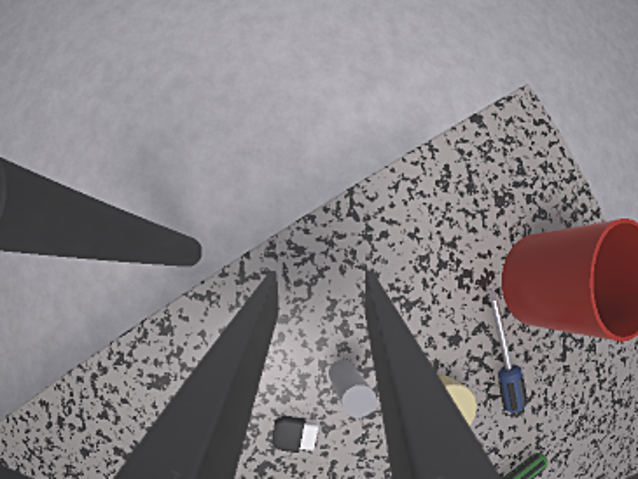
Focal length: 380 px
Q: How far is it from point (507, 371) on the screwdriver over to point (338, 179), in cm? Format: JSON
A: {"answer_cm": 92.6}
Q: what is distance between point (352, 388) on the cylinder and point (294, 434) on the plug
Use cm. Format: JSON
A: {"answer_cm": 8.7}
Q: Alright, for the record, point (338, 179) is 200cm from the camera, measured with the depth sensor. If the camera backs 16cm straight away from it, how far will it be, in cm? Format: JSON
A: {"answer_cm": 216}
